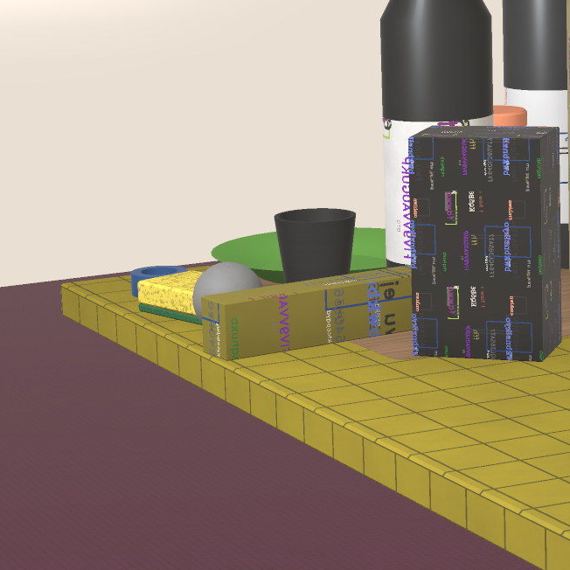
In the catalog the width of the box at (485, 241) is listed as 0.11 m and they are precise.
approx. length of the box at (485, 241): 0.17 m
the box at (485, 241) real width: 0.11 m
